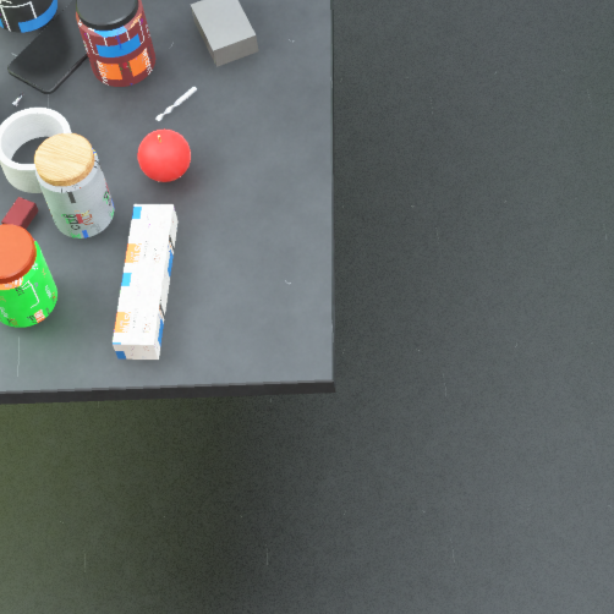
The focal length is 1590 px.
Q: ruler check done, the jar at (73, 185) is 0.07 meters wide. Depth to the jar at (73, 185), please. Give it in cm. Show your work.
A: Actual size ≈ 7.0 cm (as stated)
Edges: (44, 195), (103, 175)
Size in the image = √((103 − 44)² + (195 − 175)²) = 62 px
Depth = focal length × actual size ÷ size in the image = 1590 × 7.0 ÷ 62 = 179.5 cm
